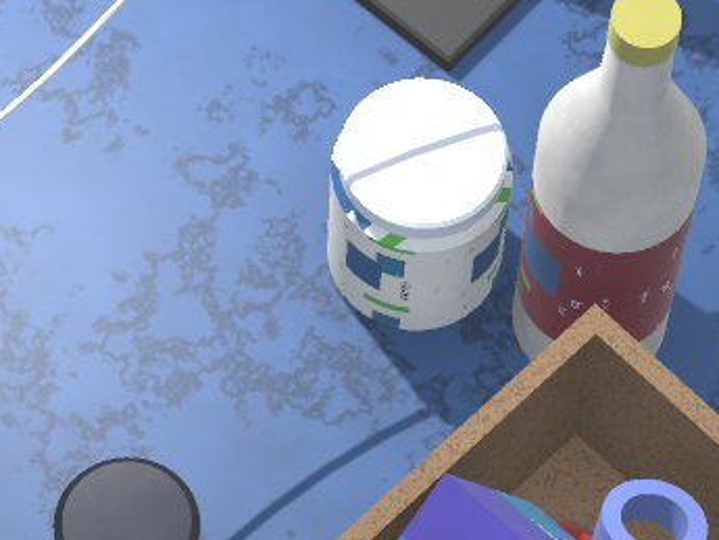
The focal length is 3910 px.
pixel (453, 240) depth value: 184 centimeters.
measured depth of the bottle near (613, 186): 174 centimeters.
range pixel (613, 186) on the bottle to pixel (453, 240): 13 centimeters.
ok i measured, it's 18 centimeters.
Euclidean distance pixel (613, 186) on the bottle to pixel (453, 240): 18 centimeters.
